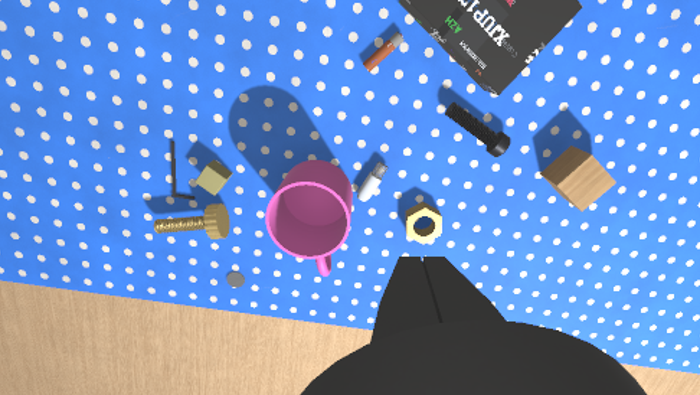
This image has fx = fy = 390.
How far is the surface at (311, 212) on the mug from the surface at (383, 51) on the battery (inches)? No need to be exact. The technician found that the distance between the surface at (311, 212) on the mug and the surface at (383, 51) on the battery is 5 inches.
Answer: 5 inches
